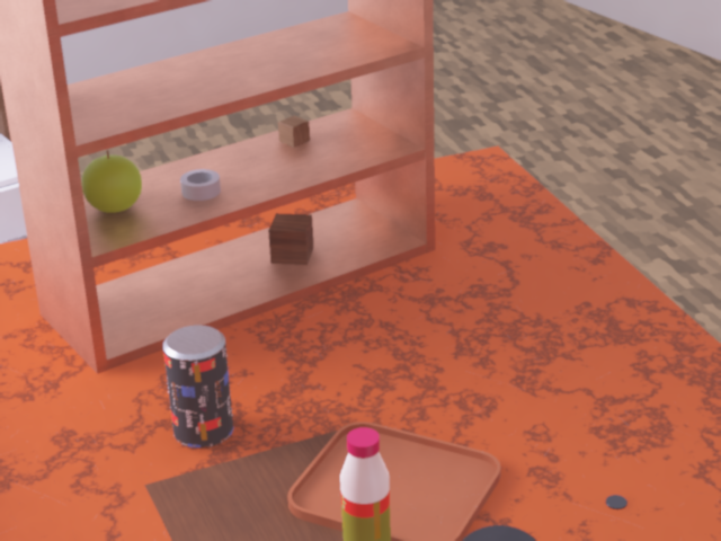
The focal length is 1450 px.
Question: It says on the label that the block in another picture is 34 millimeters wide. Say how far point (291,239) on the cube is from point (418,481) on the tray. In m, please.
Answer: Approximately 0.48 metres.

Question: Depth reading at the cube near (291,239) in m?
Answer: Approximately 1.88 metres.

